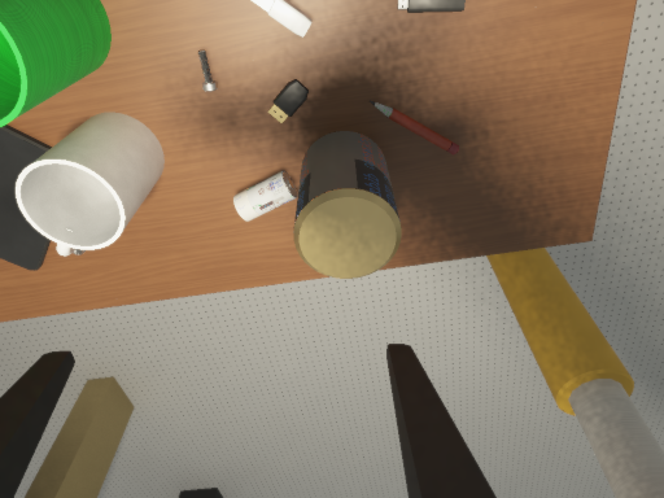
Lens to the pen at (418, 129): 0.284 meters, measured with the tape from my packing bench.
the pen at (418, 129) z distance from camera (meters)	0.284
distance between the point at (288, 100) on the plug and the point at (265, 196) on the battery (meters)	0.062
